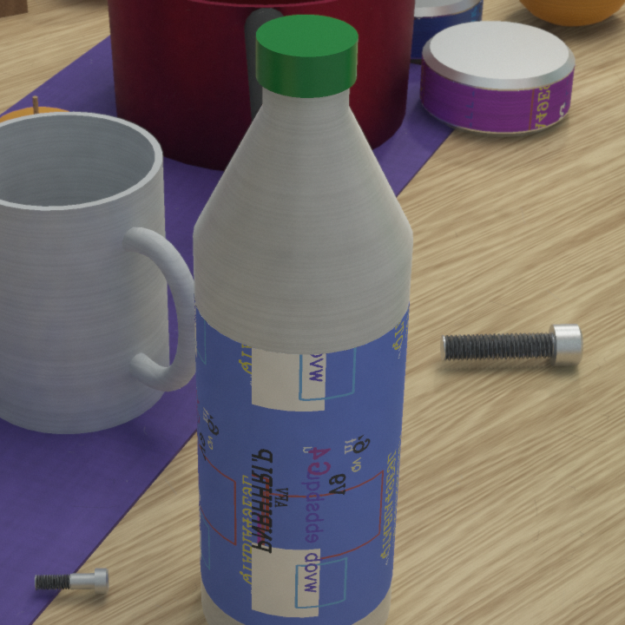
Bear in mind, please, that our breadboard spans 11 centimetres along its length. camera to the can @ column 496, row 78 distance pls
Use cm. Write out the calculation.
Real size ≈ 8.3 cm
Opposite edges: (421, 73), (572, 84)
Size in pixels = √((572 - 421)² + (84 - 73)²) = 151 px
Focal length ≈ 1650 px
Depth = focal length × real size / size in pixels = 1650 × 8.3 / 151 = 90.7 cm
